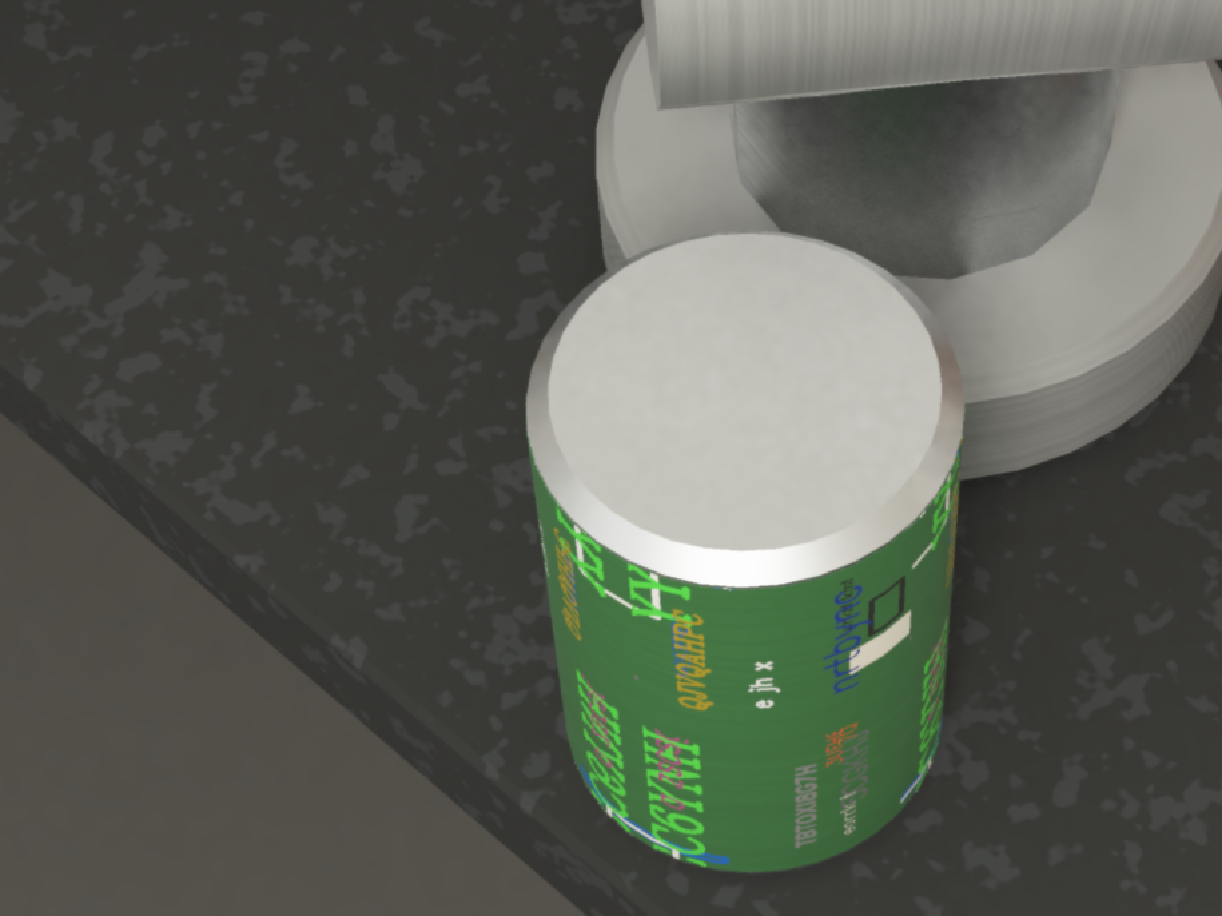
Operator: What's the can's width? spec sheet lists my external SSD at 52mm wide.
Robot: 71mm.
